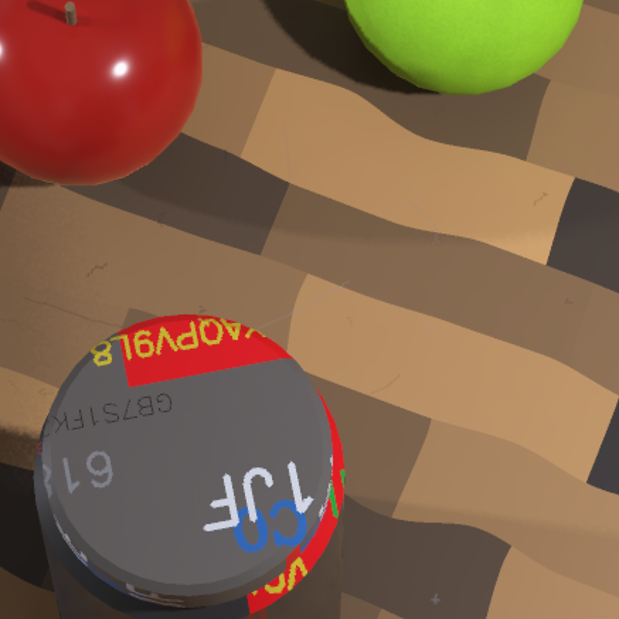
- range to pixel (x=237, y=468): 106.7 cm
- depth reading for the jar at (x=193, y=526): 106.3 cm
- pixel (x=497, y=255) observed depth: 124.1 cm
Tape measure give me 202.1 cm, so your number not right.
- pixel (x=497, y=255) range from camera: 202.1 cm
